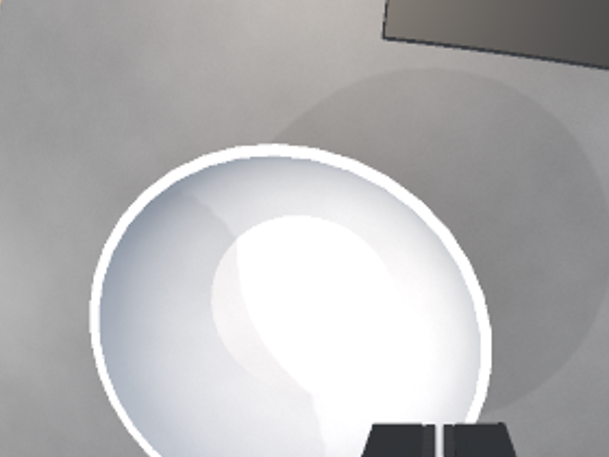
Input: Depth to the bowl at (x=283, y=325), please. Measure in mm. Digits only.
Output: 231
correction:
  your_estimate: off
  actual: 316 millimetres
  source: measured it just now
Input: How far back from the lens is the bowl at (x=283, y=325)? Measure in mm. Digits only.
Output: 316
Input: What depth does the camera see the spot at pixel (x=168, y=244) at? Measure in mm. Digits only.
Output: 294
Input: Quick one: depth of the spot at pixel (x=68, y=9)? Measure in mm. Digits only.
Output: 303
